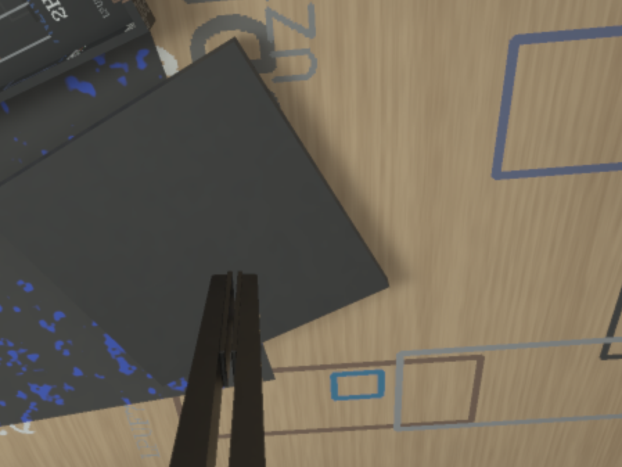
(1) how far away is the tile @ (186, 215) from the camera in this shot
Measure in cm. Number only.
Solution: 19
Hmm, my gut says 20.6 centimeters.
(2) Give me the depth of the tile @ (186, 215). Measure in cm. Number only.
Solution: 19
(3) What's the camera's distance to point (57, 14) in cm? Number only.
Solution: 15.5
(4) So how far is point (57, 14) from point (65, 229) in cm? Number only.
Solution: 6.9
